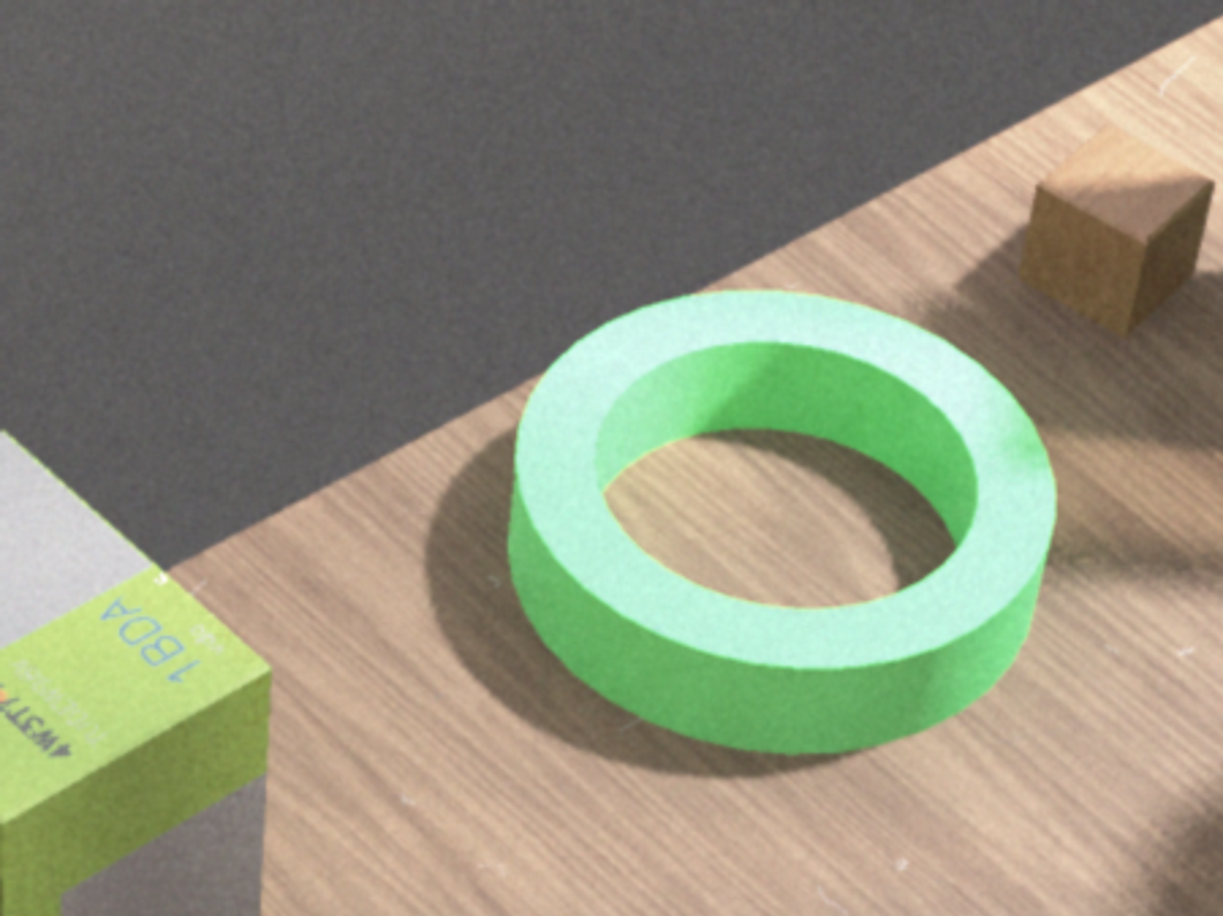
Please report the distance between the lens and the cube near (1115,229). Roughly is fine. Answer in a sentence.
The range from the camera to the cube near (1115,229) is 92 centimeters.
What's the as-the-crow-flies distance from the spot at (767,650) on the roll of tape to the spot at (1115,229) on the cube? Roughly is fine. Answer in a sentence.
The spot at (767,650) on the roll of tape and the spot at (1115,229) on the cube are 15 centimeters apart.
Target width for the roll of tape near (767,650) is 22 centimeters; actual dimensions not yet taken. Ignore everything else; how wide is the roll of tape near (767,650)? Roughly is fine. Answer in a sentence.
The true width of the roll of tape near (767,650) is 10 centimeters.
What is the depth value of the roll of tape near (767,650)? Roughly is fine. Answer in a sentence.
The camera is separated from the roll of tape near (767,650) by 83 centimeters.
